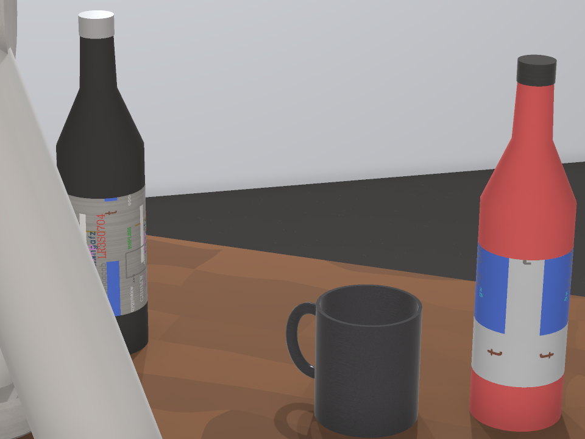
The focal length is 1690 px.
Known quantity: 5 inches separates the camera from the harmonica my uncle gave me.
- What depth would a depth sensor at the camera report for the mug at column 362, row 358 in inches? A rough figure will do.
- 52 inches
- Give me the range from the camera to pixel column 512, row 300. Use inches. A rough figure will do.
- 52 inches
